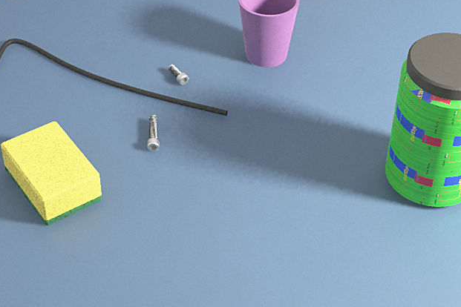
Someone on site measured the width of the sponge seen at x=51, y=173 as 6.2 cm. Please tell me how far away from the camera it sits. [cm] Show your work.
Real size = 6.2 cm (given)
Endpoints: (22, 193), (80, 151)
Size in the image = √((80 - 22)² + (193 - 151)²) = 72 px
Focal length ≈ 960 px
Depth = focal length · real size / size in the image = 960 · 6.2 / 72 = 82.7 cm
